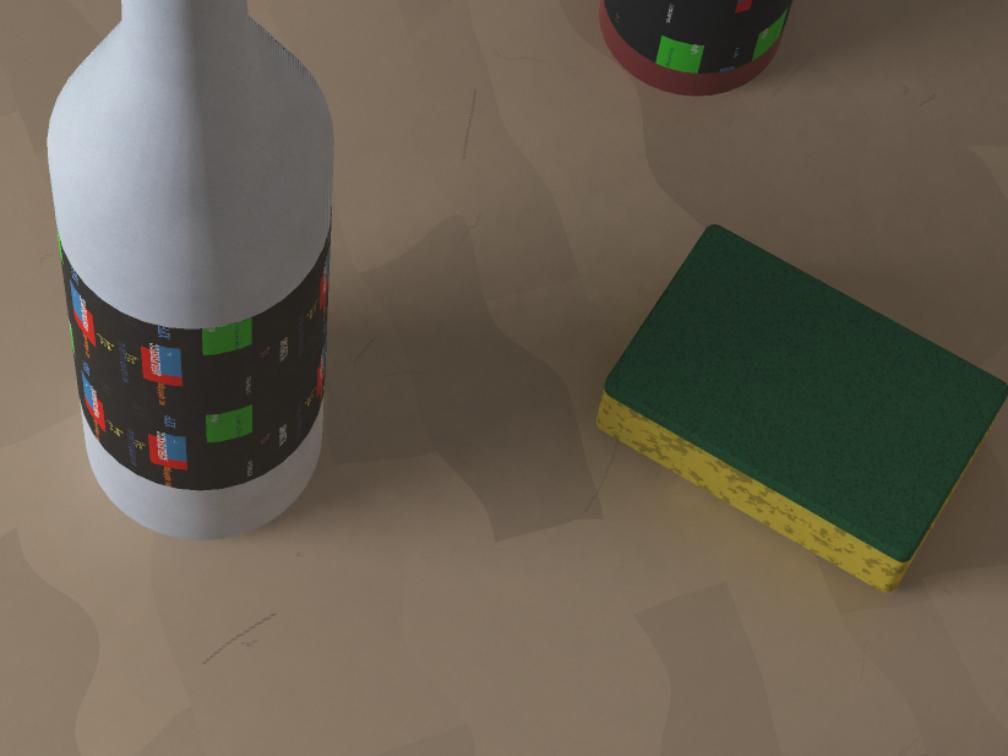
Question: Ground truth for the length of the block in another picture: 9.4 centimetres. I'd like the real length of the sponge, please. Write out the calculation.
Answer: Distance ≈ 92.1 cm
Endpoints: (647, 316), (952, 492)
Apparent span = sqrt((952 - 647)^2 + (492 - 316)^2) = 352 px
Focal length ≈ 2980 px
Real span = distance * apparent span / focal length = 92.1 * 352 / 2980 = 10.9 cm
